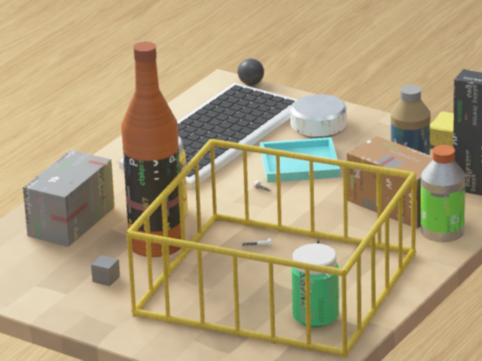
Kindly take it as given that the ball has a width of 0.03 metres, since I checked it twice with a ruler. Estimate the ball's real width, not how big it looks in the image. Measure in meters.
0.03 metres.
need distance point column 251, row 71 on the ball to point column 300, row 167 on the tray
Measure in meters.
Roughly 0.2 metres.
